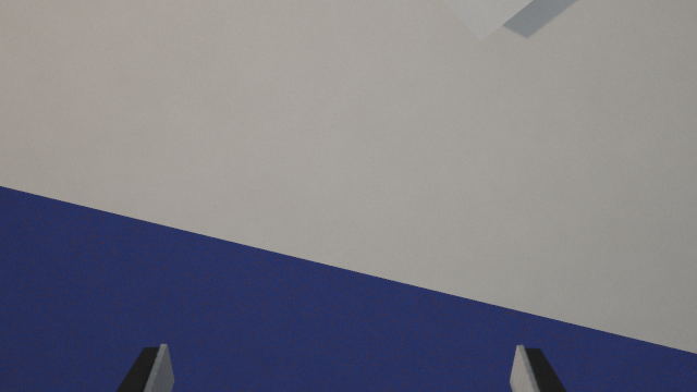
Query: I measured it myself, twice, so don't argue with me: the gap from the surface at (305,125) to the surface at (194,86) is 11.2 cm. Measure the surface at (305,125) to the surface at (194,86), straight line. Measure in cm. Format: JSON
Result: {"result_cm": 11.2}
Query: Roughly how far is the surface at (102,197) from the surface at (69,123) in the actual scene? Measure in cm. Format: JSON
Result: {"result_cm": 9.7}
